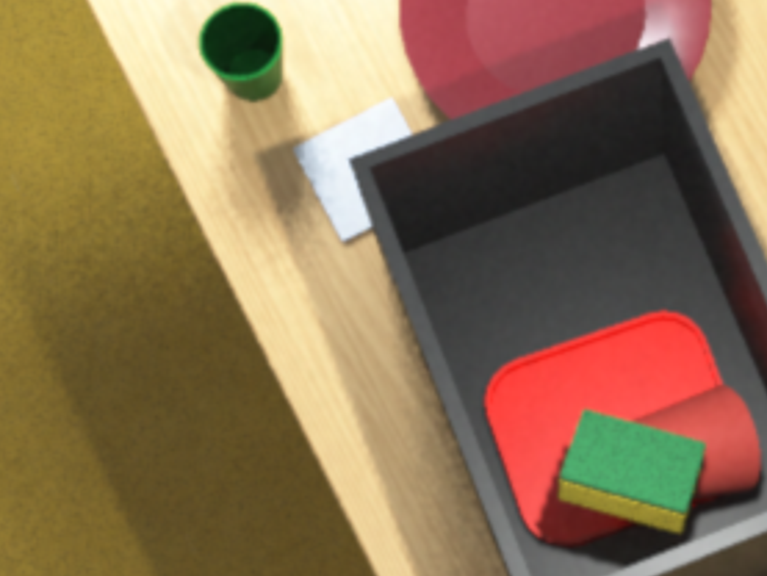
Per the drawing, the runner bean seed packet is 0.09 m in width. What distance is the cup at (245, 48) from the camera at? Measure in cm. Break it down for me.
Actual span ≈ 8.0 cm
Edge pixels: (213, 13), (281, 82)
Span in the image = √((281 − 213)² + (82 − 13)²) = 97 px
Focal length ≈ 2810 px
Depth = focal length × actual span ÷ span in the image = 2810 × 8.0 ÷ 97 = 231.8 cm
